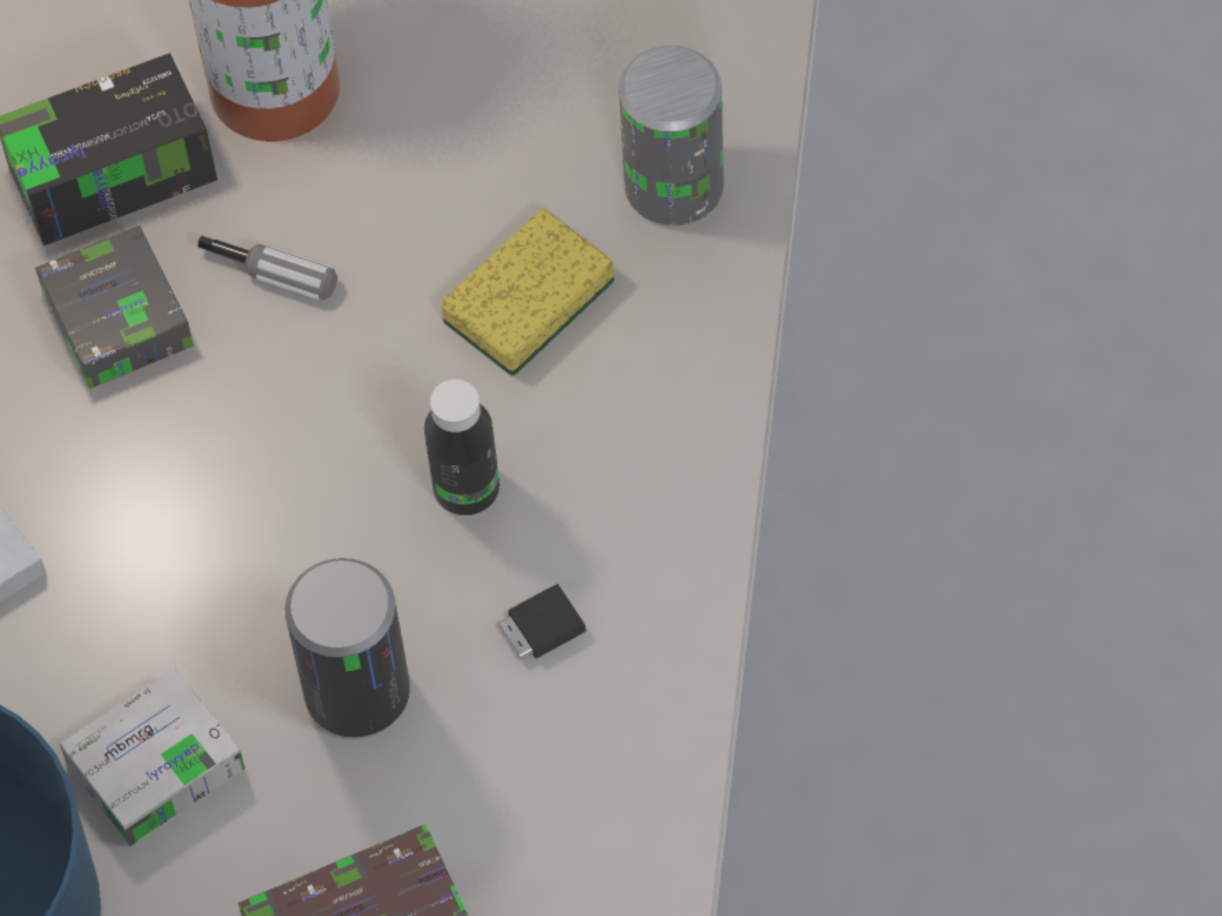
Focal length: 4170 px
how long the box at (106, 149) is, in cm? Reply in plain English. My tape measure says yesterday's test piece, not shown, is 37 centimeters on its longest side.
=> Maybe 13 centimeters.
